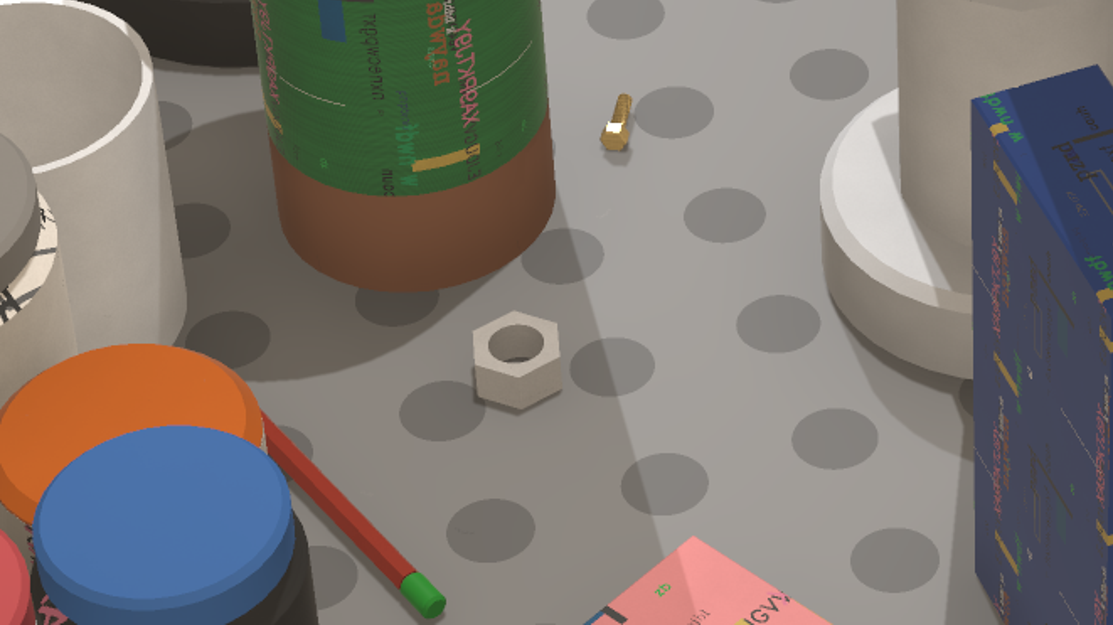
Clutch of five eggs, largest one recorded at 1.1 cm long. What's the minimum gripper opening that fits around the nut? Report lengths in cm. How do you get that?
Distance from the camera ≈ 141.0 cm
Edges: (474, 364), (560, 356)
Span in pixels = √((560 - 474)² + (364 - 356)²) = 86 px
Focal length ≈ 4670 px
Physical span = distance from the camera · span in pixels / focal length = 141.0 · 86 / 4670 = 2.6 cm
